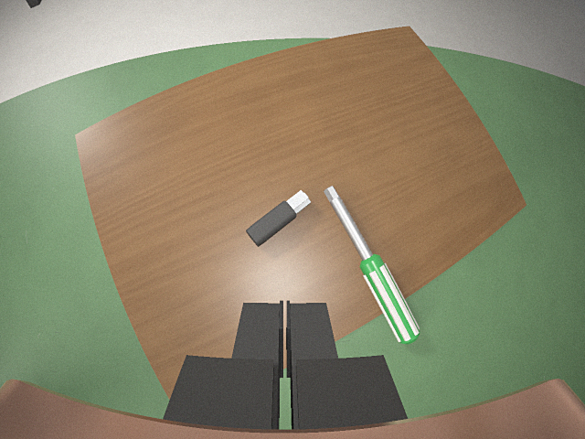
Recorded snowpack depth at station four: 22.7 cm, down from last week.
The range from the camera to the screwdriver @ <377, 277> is 20.9 cm.
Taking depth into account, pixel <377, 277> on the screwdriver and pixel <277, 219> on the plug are 8.3 cm apart.
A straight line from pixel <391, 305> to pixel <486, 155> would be 19.9 cm long.
